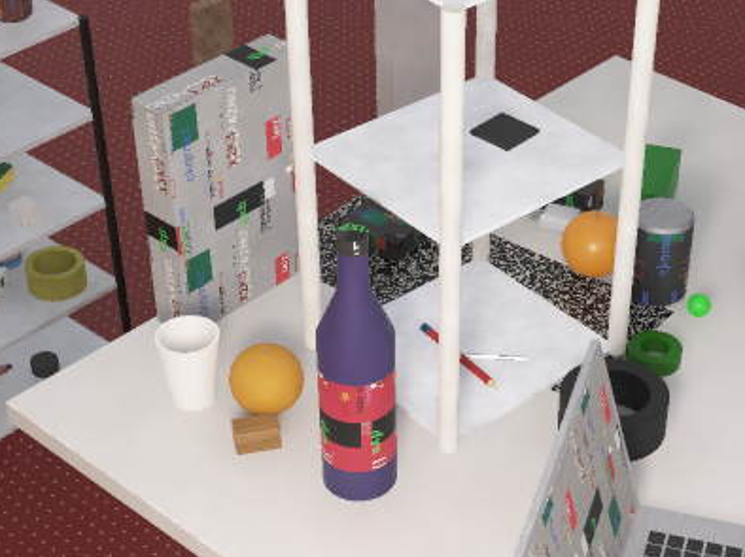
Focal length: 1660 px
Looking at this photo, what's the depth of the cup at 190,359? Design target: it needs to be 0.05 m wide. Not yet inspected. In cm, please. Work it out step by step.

Actual size: about 5.4 cm
Edges: (163, 363), (216, 363)
Size in pixels = 216 - 163 = 53 px
Distance from the camera = focal length * actual size / size in pixels = 1660 * 5.4 / 53 = 169.1 cm
